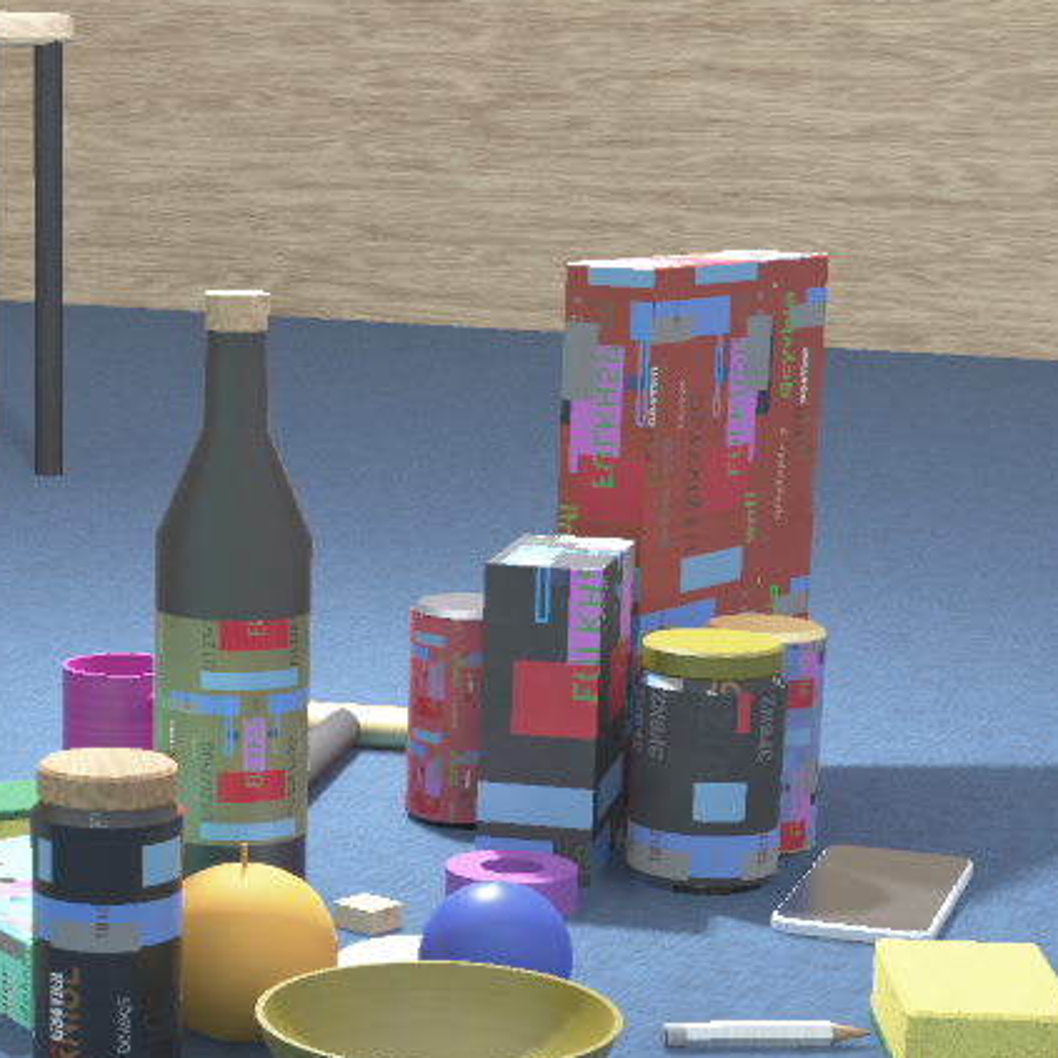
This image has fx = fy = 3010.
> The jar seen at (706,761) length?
13 cm
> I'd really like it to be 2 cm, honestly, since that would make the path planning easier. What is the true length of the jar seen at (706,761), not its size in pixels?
13 cm
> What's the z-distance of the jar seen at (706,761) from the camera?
151 cm
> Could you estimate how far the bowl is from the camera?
125 cm
